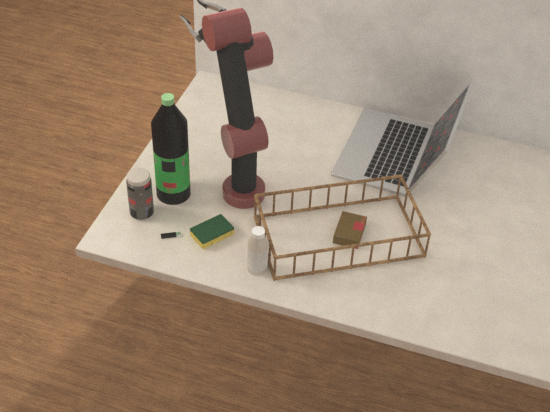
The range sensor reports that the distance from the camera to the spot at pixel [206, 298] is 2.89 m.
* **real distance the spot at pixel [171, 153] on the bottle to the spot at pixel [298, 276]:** 0.43 m
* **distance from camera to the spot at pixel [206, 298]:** 2.89 m
